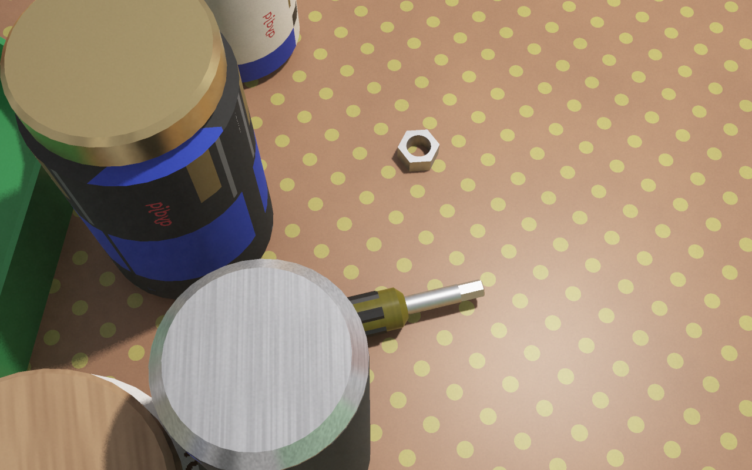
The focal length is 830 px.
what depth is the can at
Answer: 19.5 cm
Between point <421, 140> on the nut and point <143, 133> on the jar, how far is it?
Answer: 16.3 cm
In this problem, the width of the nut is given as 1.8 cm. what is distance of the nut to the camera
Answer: 37.6 cm
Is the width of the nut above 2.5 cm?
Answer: no
